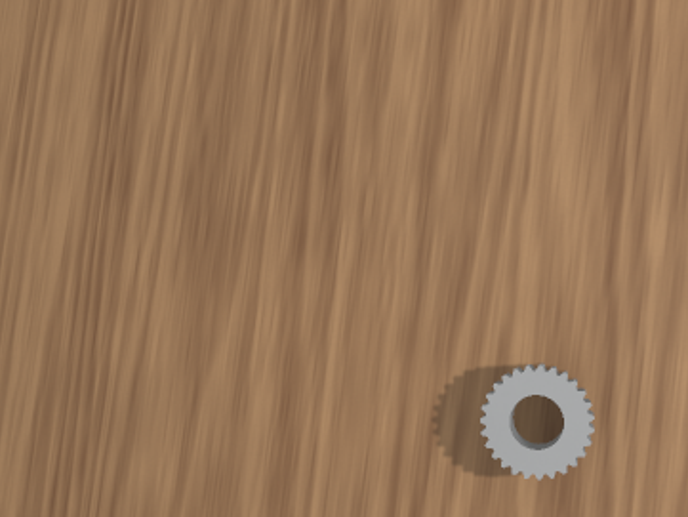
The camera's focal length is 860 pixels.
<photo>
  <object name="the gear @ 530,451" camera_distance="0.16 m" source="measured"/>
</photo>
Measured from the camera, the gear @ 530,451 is 0.16 m away.
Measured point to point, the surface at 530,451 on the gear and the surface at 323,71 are 0.09 m apart.
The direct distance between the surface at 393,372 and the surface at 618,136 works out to 0.07 m.
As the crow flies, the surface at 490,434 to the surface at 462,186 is 0.05 m.
